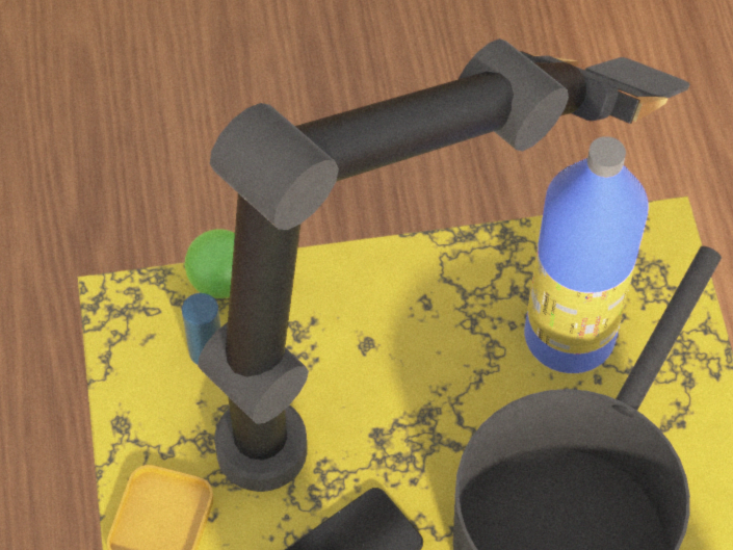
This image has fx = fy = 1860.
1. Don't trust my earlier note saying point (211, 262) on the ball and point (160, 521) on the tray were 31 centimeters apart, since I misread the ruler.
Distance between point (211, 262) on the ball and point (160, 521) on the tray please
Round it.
25 centimeters
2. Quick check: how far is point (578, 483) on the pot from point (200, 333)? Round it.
37 centimeters
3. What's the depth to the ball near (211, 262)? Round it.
176 centimeters
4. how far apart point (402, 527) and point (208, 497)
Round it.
18 centimeters
